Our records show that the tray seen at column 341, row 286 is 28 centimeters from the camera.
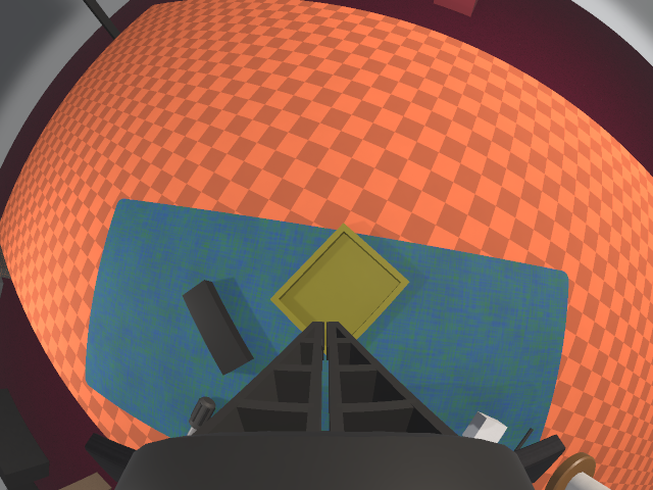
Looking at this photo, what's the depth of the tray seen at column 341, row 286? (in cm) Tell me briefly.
You said it's 28 centimeters.
